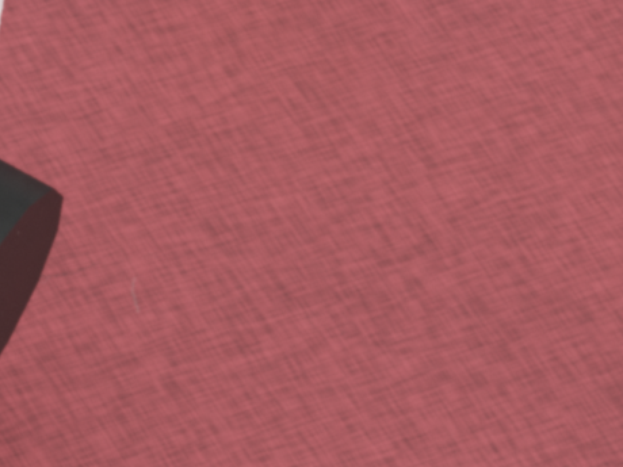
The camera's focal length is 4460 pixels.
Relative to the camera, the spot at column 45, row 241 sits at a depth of 1.56 m.
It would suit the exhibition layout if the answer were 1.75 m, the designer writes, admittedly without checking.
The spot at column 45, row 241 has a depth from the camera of 1.56 m.
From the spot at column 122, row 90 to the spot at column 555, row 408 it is 0.22 m.
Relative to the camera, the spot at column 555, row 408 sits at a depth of 1.74 m.
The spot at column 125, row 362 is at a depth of 1.7 m.
